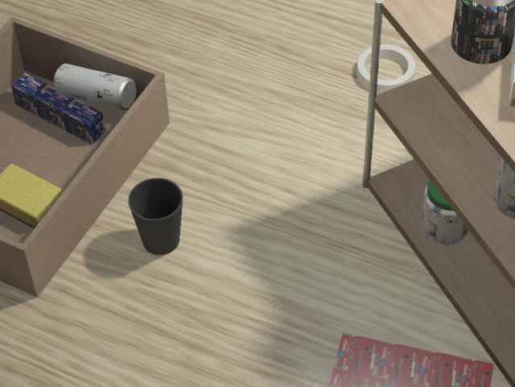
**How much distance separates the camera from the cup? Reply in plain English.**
The camera sees the cup at a depth of 1.94 meters.

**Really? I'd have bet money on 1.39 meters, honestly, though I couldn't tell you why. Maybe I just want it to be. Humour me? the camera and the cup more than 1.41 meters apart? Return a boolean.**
true

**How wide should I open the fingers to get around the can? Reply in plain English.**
The true width of the can is 0.05 meters.

